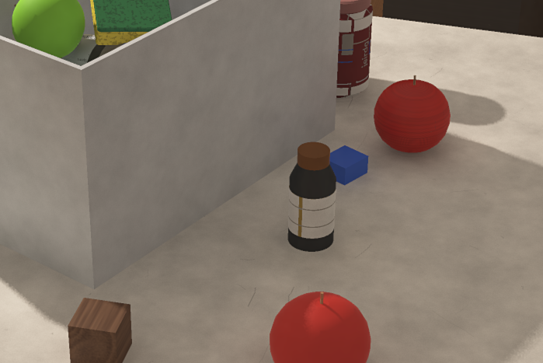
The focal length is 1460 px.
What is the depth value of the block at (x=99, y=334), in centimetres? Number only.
119
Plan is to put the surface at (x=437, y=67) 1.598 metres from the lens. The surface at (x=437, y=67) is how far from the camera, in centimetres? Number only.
170.6
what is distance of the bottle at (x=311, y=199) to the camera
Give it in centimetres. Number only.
133.7
